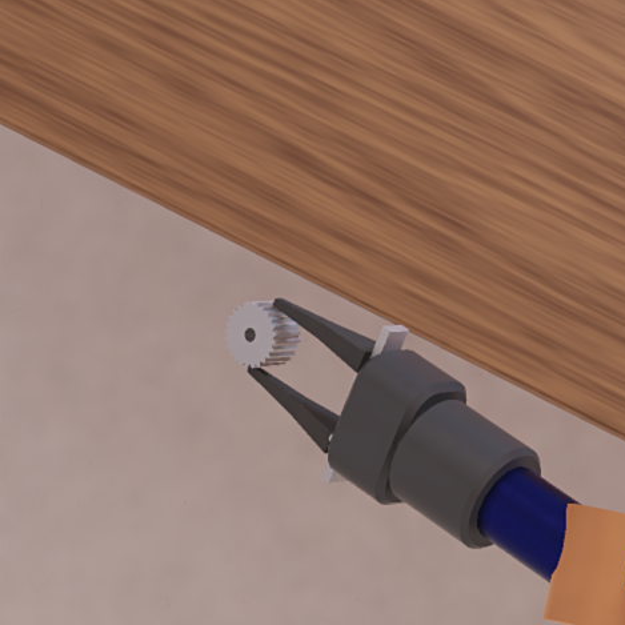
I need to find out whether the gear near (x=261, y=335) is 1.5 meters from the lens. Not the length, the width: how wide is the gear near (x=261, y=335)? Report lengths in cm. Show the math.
Distance from the camera ≈ 173.8 cm
Edges: (228, 334), (299, 334)
Size in the image = 299 − 228 = 71 px
Focal length ≈ 3290 px
Real size = distance from the camera × size in the image / focal length = 173.8 × 71 / 3290 = 3.8 cm
